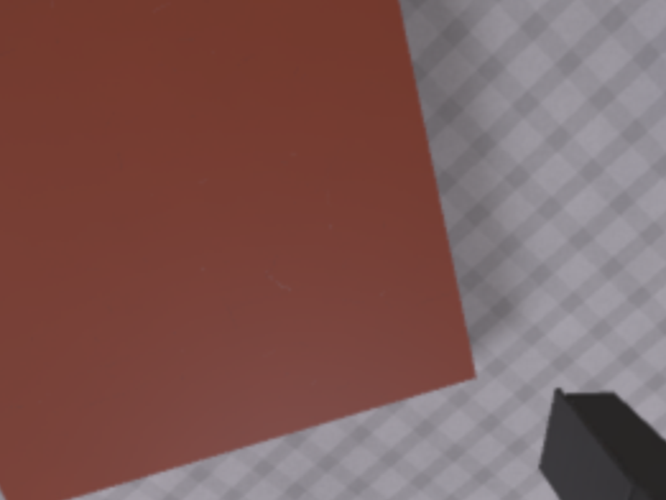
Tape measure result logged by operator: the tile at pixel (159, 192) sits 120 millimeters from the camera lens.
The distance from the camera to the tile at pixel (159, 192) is 120 millimeters.
